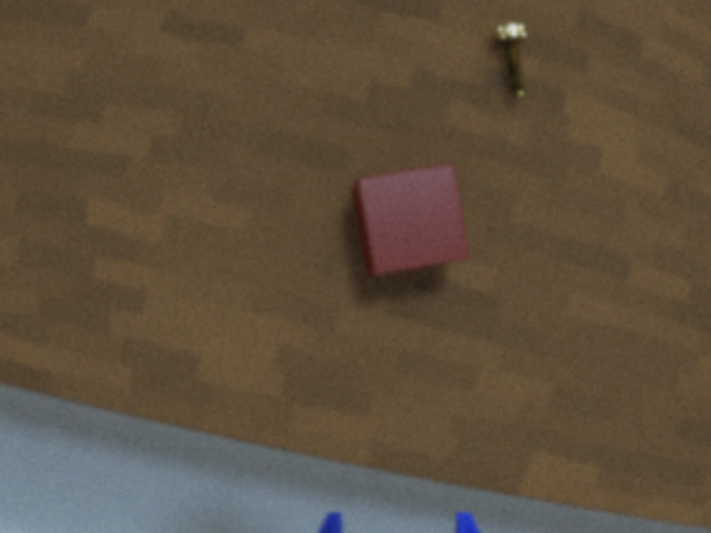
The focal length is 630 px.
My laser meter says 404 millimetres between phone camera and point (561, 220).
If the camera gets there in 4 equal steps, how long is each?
101 millimetres

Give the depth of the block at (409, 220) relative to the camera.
Approximately 343 millimetres

